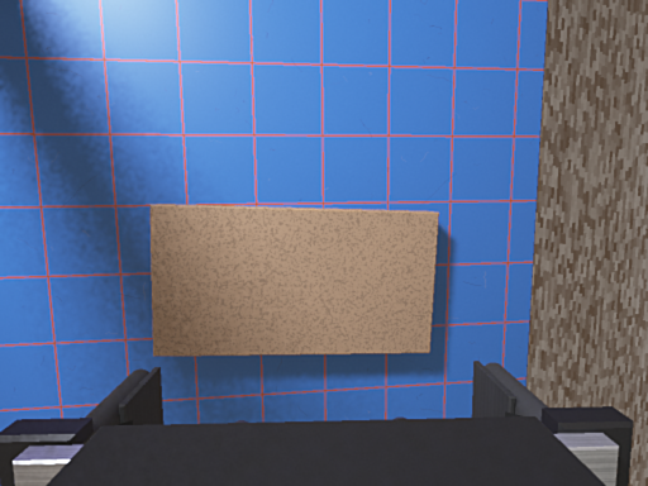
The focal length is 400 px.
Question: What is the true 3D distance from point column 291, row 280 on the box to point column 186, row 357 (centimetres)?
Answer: Around 10 cm.

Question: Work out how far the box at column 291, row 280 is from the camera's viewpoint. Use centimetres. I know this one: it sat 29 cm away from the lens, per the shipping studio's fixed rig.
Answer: According to the information above, 29 cm.

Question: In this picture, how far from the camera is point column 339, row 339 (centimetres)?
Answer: It's 30 cm away.

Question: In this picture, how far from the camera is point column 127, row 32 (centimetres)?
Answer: 28 cm.

